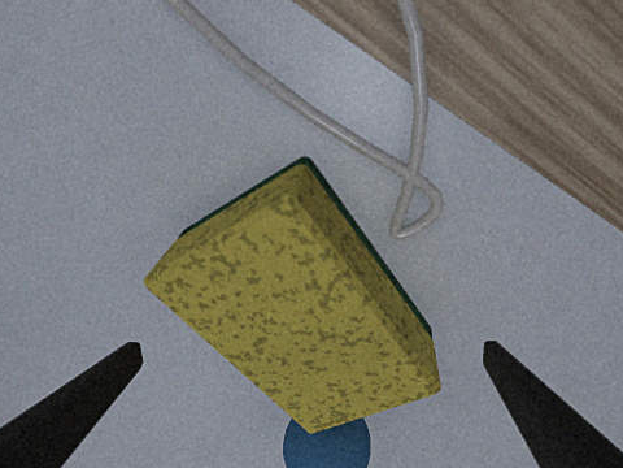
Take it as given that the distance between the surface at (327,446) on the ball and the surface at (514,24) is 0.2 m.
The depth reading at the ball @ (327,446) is 0.195 m.
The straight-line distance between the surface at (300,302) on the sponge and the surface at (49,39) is 0.129 m.
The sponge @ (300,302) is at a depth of 0.144 m.
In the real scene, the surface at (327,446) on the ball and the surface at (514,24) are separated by 0.2 m, point to point.
